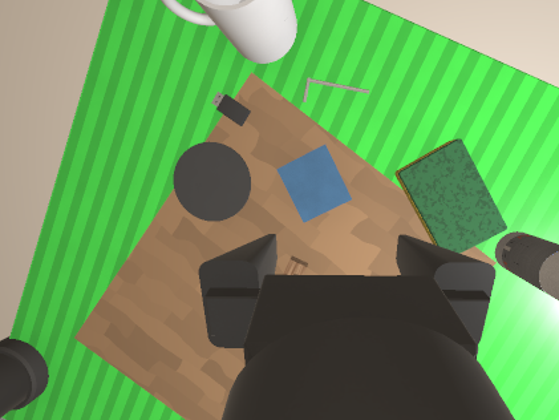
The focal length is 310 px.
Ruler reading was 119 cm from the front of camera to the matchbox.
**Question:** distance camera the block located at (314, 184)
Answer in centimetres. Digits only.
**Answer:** 30.6

